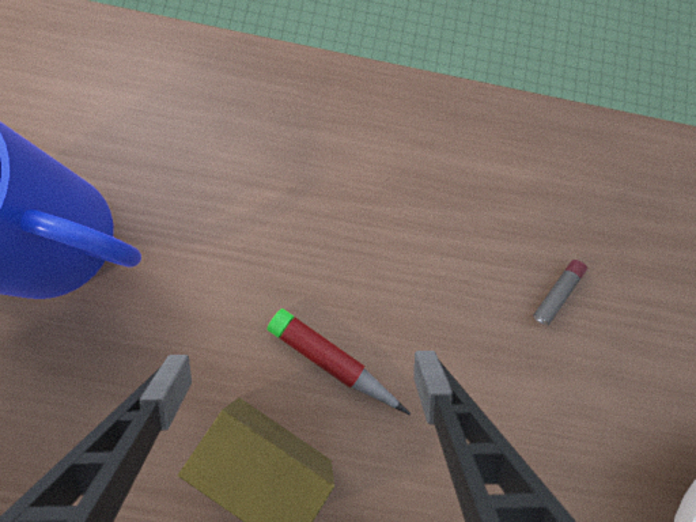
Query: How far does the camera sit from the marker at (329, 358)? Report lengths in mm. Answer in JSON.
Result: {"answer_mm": 260}
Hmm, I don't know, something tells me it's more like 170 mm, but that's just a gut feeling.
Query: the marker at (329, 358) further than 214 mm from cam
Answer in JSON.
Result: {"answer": true}
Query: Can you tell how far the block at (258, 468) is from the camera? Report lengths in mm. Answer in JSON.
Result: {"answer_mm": 215}
